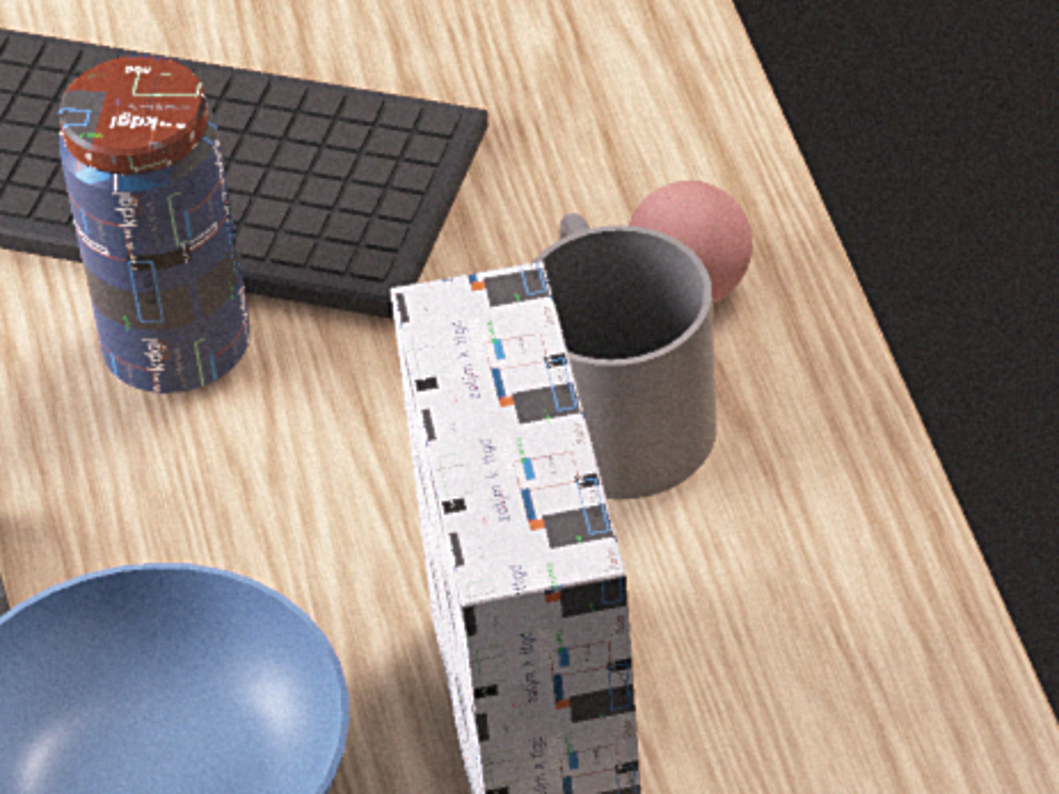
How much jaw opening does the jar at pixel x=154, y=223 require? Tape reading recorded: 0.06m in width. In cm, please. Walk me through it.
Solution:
Real size = 6.0 cm (as stated)
There's nothing to calculate: the width is 6.0 cm.
